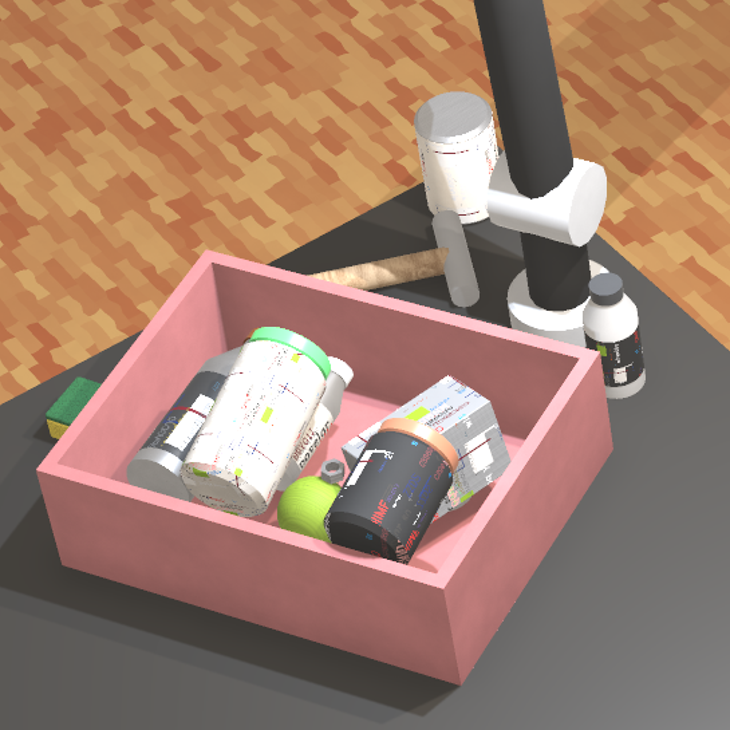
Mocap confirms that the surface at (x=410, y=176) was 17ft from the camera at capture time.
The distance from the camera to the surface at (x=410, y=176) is 17ft.
